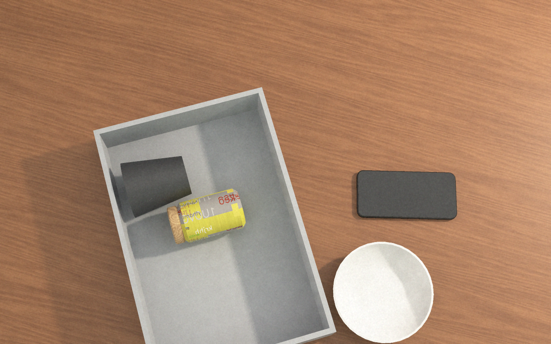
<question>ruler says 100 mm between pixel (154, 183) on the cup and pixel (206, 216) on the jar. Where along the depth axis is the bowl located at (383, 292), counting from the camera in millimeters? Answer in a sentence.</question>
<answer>The z-distance from the camera to the bowl located at (383, 292) is 1369 mm.</answer>
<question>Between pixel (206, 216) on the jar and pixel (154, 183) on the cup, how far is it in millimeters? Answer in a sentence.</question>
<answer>Going straight from pixel (154, 183) on the cup to pixel (206, 216) on the jar covers 100 mm.</answer>
